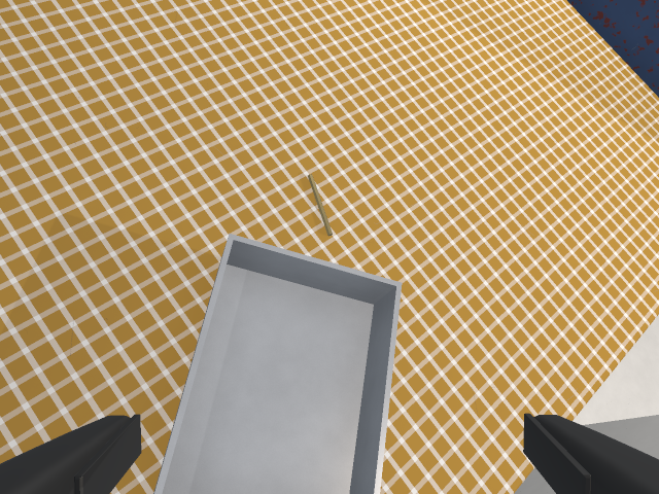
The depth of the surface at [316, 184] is 50.8 cm.
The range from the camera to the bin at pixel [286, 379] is 41.9 cm.
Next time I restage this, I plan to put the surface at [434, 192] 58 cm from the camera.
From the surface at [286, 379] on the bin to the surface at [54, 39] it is 38.1 cm.
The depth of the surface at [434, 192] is 54.9 cm.
